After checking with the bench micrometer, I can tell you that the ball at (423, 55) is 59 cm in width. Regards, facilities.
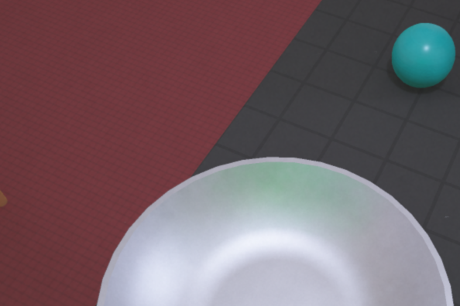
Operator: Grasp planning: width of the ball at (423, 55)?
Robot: I think there's been a mix-up: it looks like 3.8 cm, not 59 cm.
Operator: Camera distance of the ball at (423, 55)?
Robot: about 32.7 cm
